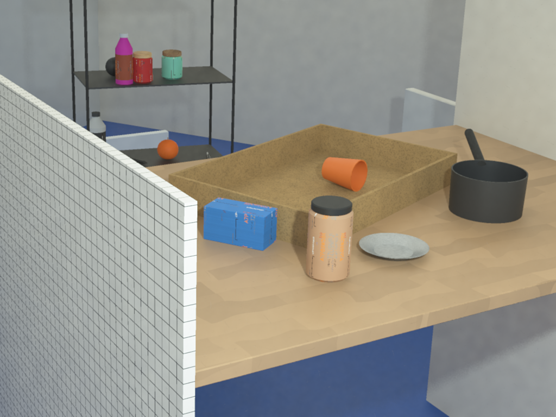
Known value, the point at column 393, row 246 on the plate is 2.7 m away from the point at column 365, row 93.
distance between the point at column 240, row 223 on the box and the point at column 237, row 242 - 0.03 m
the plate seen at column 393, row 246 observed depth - 1.48 m
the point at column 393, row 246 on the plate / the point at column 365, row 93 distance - 2.7 m
